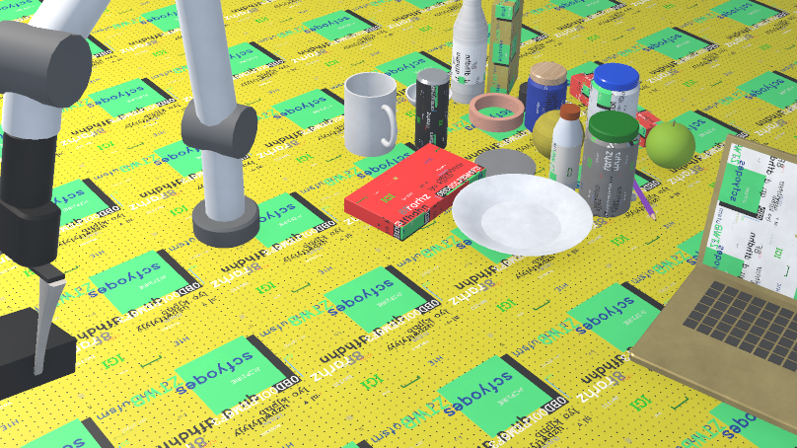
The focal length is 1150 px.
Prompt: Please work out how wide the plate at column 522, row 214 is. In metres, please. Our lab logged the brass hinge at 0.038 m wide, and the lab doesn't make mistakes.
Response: about 0.21 m

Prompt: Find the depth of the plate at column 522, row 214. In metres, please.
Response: about 1.74 m

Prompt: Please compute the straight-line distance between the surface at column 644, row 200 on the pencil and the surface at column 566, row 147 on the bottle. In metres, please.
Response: about 0.15 m

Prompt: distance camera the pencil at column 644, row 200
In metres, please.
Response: about 1.76 m

